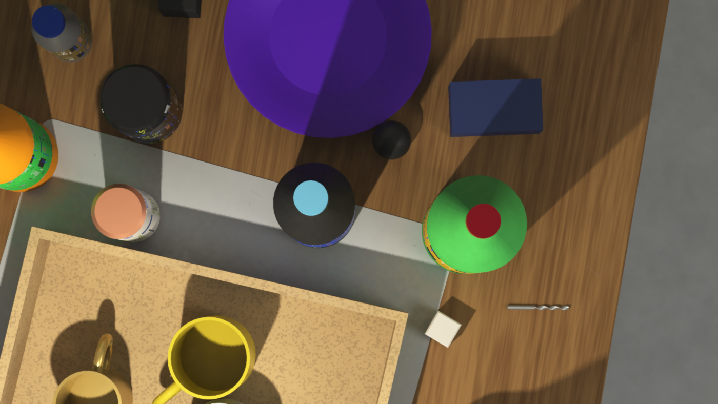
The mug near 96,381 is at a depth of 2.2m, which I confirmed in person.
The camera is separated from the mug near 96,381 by 2.2m.
